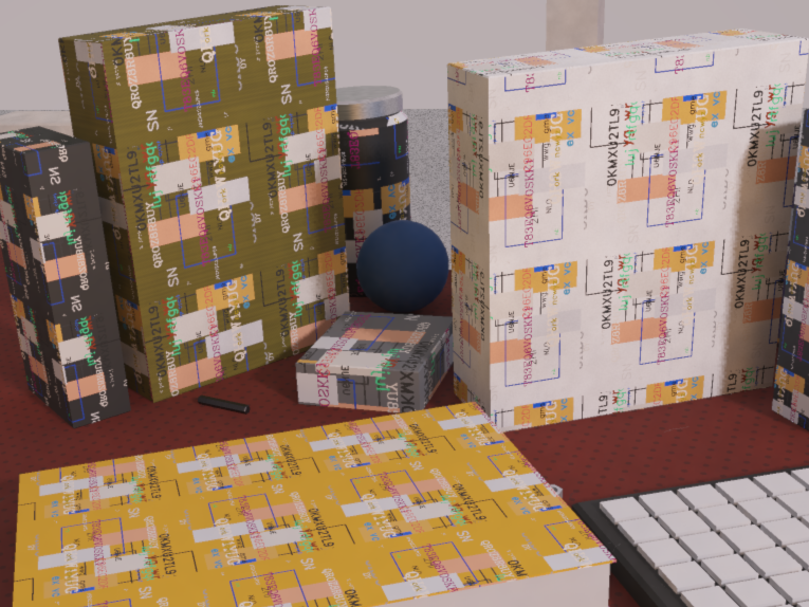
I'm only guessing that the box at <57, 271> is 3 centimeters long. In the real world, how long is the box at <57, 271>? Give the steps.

Depth ~ 66.9 cm
Opposite edges: (32, 127), (89, 423)
Apparent size = sqrt((89 - 32)**2 + (423 - 127)**2) = 301 px
Focal length ~ 1110 px
Real size = depth * apparent size / focal length = 66.9 * 301 / 1110 = 18.1 cm
